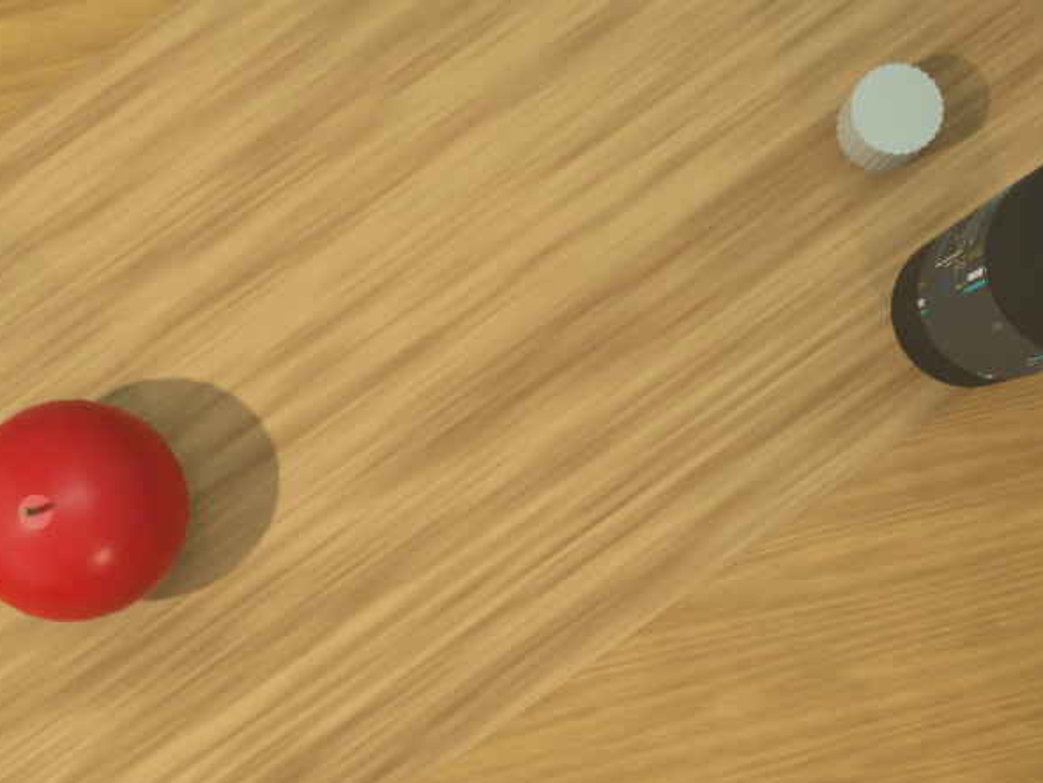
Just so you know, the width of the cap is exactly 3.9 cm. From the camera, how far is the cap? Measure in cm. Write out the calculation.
Real size ≈ 3.9 cm (given)
Endpoints: (849, 156), (927, 78)
Size in the image = √((927 - 849)² + (156 - 78)²) = 110 px
Focal length ≈ 1360 px
Distance = focal length · real size / size in the image = 1360 · 3.9 / 110 = 48.2 cm
